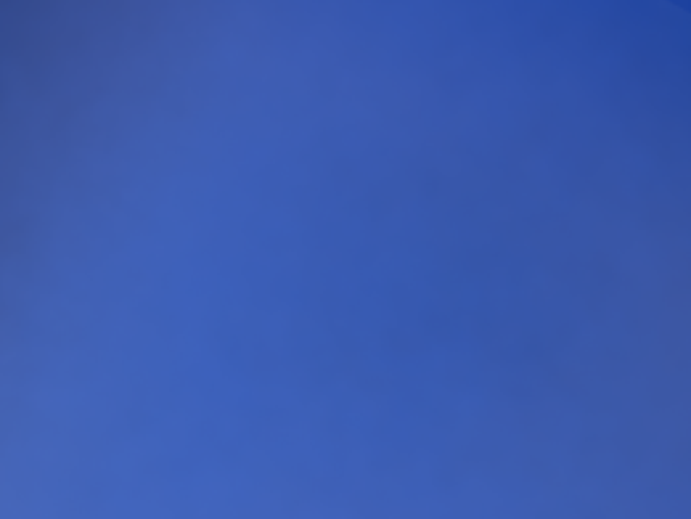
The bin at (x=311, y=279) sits 17 cm from the camera.
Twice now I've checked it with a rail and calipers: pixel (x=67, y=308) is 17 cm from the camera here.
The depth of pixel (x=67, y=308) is 17 cm.
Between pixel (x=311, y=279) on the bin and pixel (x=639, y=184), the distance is 5 cm.
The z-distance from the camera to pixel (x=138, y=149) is 17 cm.
